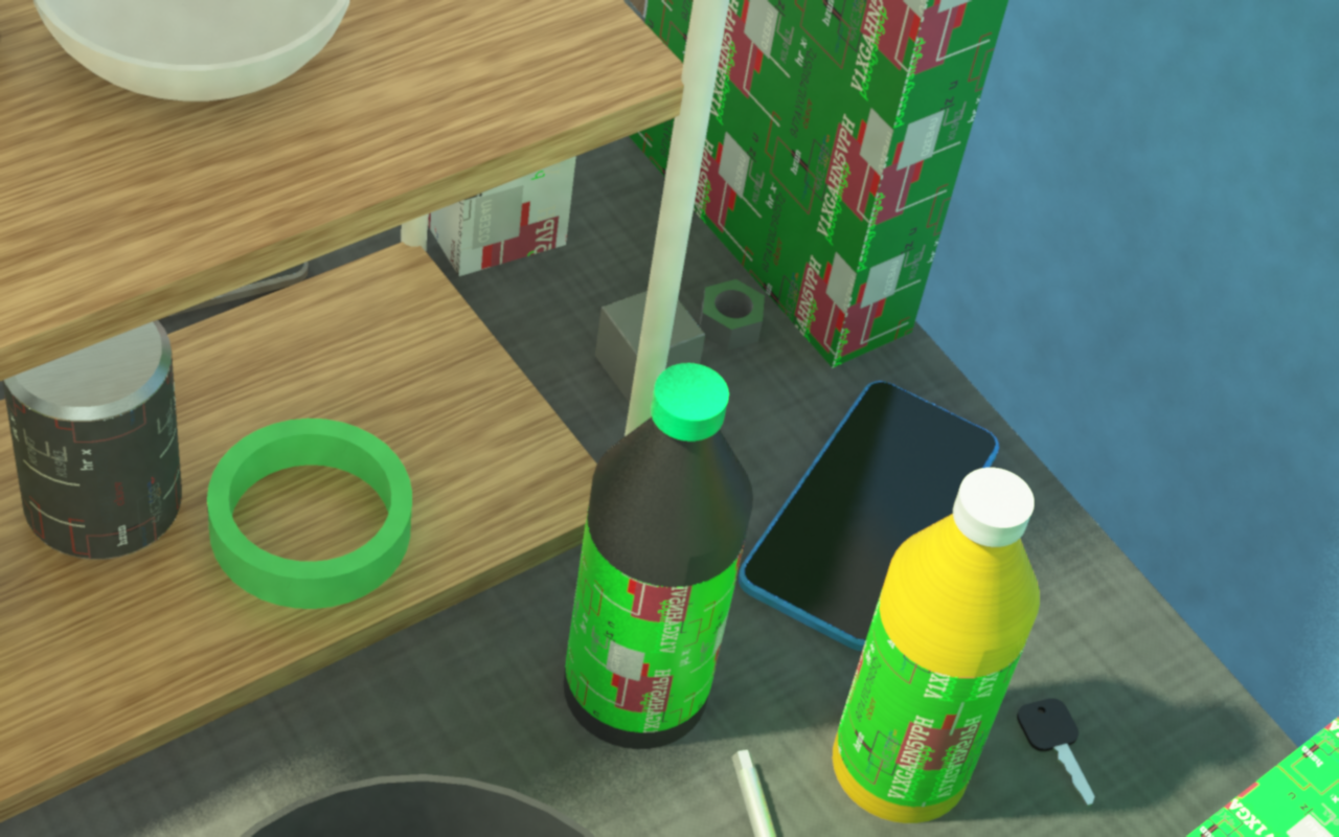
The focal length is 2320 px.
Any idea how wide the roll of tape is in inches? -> 3.7
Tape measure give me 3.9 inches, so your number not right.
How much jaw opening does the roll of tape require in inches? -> 3.9
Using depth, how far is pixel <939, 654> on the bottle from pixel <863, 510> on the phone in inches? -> 8.9
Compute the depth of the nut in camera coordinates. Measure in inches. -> 52.1
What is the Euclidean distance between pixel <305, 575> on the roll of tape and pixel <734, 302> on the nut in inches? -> 12.8
